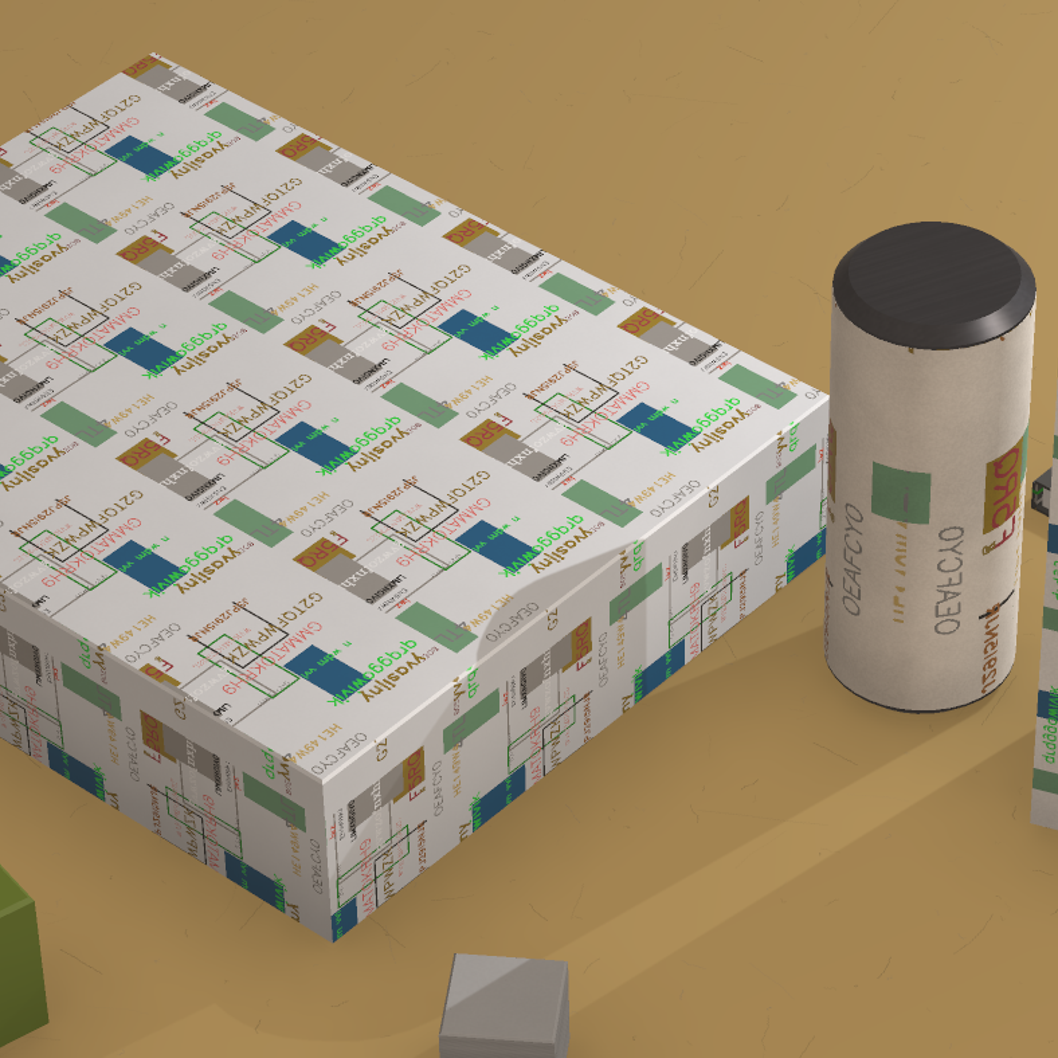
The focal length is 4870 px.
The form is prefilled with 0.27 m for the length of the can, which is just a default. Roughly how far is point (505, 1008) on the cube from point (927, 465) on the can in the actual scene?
0.19 m.

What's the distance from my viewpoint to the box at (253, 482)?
1.32 m.

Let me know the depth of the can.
1.27 m.

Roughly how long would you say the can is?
0.14 m.

